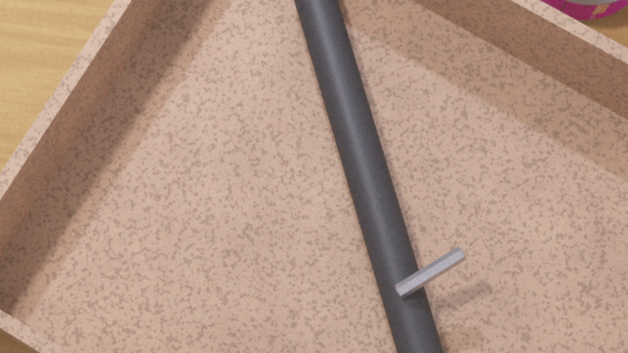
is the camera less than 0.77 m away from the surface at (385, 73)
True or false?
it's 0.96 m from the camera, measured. False
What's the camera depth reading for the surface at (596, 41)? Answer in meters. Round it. The camera is 0.89 m from the surface at (596, 41).
